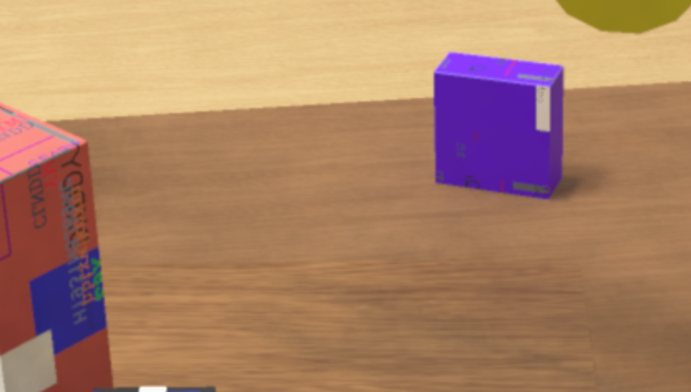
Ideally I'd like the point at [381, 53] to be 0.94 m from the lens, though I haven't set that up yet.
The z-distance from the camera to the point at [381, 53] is 3.15 m.
